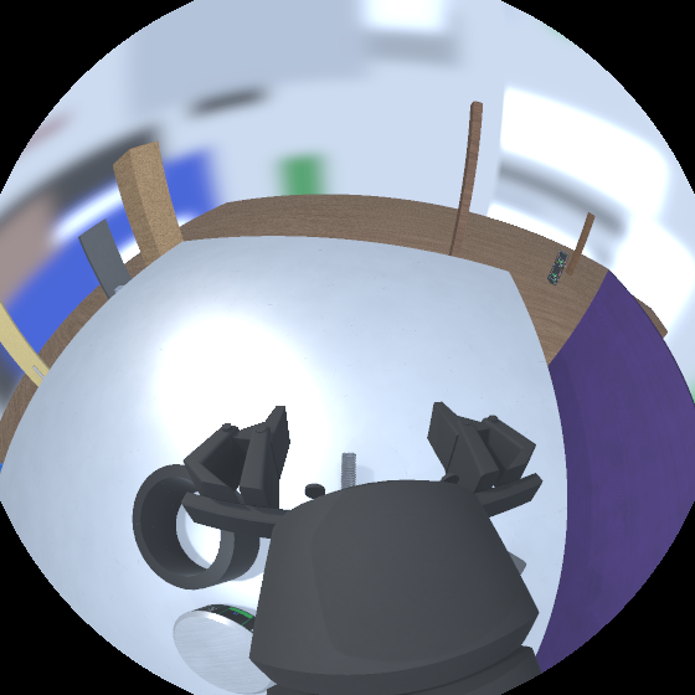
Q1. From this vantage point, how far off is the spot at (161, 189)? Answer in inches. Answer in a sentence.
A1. Its depth is about 51.2 inches.

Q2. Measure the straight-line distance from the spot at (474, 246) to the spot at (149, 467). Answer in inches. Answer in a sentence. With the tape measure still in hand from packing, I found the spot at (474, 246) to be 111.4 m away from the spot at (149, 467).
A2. It looks closer to 111.4 inches, so I'd double-check that 111.4 m.

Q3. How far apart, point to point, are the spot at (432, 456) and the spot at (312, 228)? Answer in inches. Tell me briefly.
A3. approx 105.4 inches

